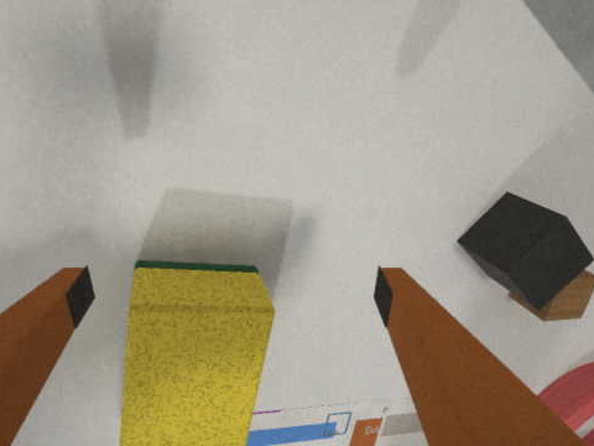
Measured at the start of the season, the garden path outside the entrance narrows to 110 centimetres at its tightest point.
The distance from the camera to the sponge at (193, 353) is 16 centimetres.
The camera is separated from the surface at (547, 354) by 30 centimetres.
